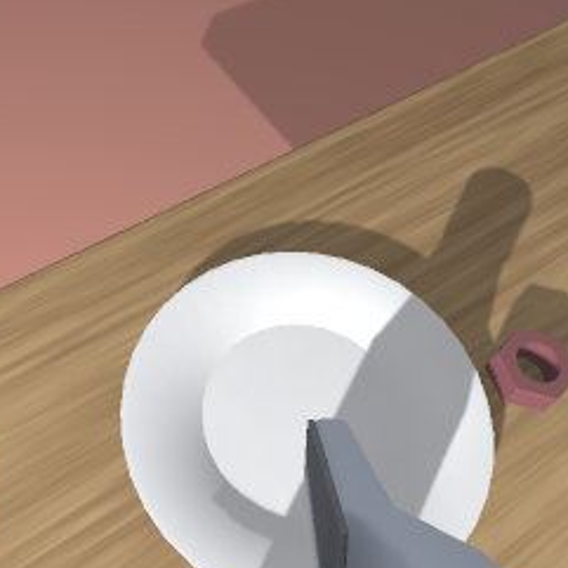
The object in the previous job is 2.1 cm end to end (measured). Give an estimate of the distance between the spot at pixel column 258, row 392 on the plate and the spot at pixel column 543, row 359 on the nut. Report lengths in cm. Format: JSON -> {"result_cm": 13.9}
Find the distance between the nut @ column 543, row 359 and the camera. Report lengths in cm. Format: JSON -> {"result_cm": 33.7}
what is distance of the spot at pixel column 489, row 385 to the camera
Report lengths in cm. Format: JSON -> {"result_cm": 33.4}
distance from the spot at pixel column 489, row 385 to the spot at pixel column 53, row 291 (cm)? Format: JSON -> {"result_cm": 21.8}
